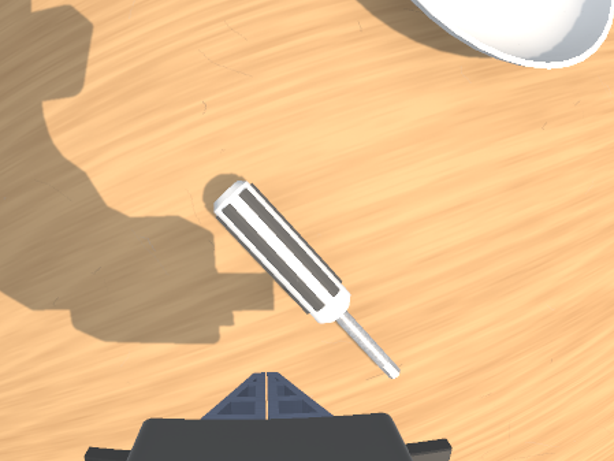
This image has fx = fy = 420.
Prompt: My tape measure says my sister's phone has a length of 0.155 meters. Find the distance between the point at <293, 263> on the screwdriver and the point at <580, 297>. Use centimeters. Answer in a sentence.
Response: The straight-line distance between the point at <293, 263> on the screwdriver and the point at <580, 297> is 18.6 cm.

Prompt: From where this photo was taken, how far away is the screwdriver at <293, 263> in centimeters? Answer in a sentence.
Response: The camera sees the screwdriver at <293, 263> at a depth of 18.4 cm.

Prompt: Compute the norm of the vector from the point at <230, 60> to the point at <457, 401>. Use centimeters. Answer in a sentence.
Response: Going straight from the point at <230, 60> to the point at <457, 401> covers 22.5 cm.

